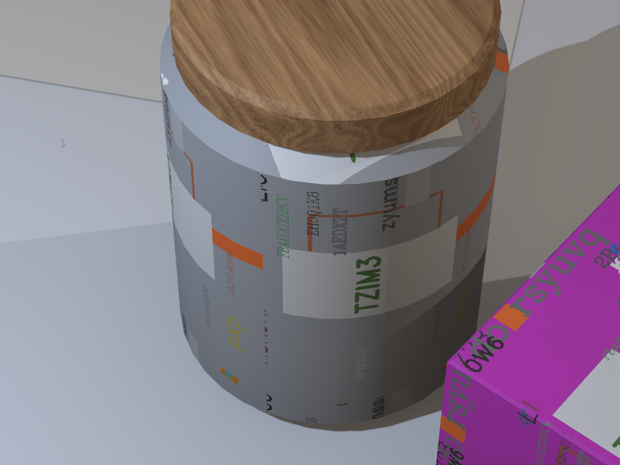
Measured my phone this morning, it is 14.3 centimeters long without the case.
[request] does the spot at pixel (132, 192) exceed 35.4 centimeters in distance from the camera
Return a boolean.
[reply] true
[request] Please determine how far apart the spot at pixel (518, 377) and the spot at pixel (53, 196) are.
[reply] A straight line from the spot at pixel (518, 377) to the spot at pixel (53, 196) would be 19.7 centimeters long.
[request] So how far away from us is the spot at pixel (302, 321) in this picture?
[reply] The spot at pixel (302, 321) is at a depth of 45.5 centimeters.
